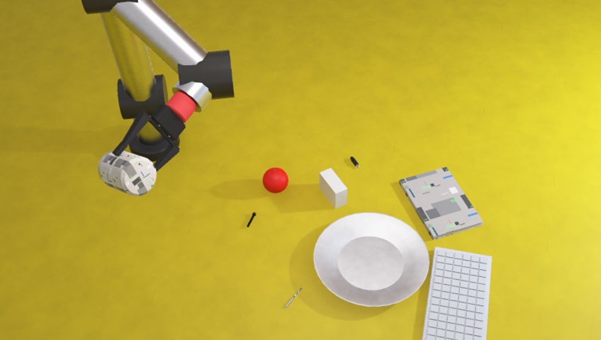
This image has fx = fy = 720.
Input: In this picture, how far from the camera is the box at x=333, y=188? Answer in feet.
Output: 5.7 ft
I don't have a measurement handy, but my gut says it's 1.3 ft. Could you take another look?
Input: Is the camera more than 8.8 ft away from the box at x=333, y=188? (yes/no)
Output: no
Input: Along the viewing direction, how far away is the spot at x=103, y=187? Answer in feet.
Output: 6 ft
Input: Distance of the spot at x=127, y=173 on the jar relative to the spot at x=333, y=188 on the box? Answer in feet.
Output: 1.7 ft
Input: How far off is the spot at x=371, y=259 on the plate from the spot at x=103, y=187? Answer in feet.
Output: 2.3 ft
